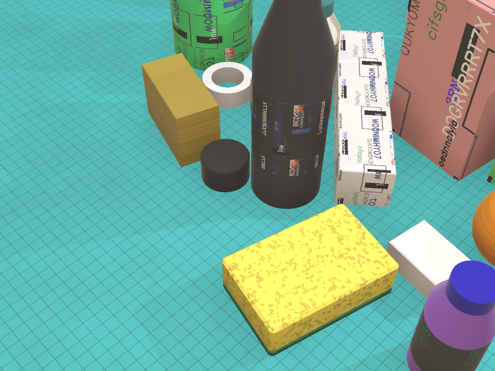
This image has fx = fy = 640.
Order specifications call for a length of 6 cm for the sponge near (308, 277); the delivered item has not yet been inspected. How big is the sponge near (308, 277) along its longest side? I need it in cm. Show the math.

Distance from the camera ≈ 46.7 cm
Edges: (240, 311), (374, 238)
Apparent size = √((374 - 240)² + (311 - 238)²) = 153 px
True size = distance from the camera · apparent size / focal length = 46.7 · 153 / 640 = 11.2 cm
